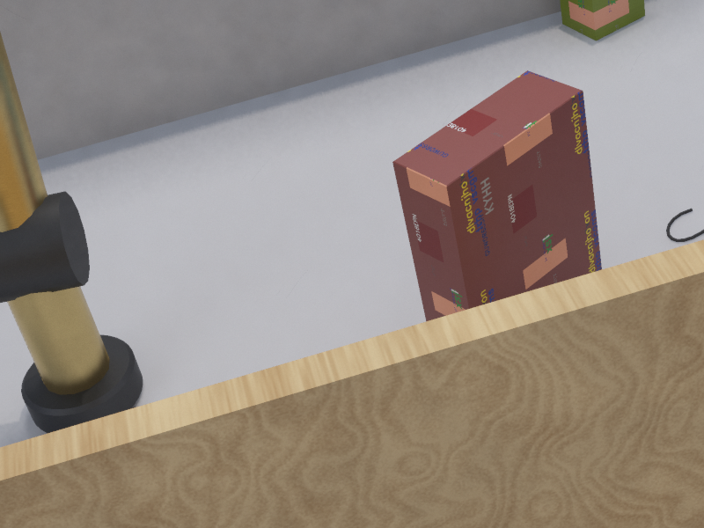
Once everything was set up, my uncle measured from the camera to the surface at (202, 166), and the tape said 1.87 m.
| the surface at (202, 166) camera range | 1.87 m |
